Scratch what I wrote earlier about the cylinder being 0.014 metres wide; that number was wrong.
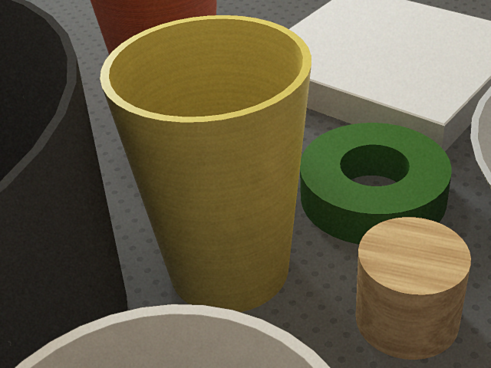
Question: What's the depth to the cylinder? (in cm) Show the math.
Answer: True span ~ 3.9 cm
Edge pixels: (358, 278), (464, 297)
Span in the image = sqrt((464 - 358)**2 + (297 - 278)**2) = 108 px
Focal length ~ 730 px
Distance = focal length * true span / span in the image = 730 * 3.9 / 108 = 26.4 cm
